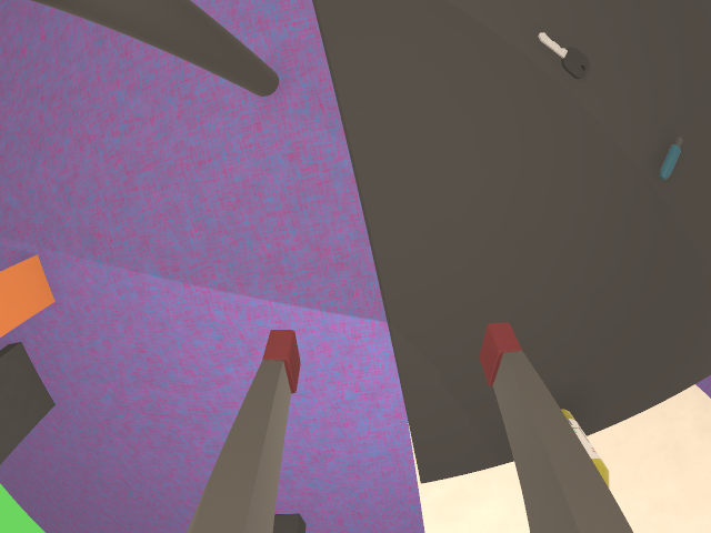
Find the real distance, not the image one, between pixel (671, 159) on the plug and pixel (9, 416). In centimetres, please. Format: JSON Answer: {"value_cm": 228.8}
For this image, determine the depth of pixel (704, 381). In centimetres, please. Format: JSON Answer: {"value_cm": 133.7}
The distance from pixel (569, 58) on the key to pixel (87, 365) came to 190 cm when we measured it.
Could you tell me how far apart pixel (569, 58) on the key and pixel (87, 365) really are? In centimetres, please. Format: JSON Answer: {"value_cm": 190}
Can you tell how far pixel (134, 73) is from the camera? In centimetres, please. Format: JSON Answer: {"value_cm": 94.3}
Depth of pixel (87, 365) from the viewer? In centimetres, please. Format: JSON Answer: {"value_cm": 131.8}
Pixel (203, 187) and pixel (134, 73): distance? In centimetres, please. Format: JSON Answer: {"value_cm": 49.3}
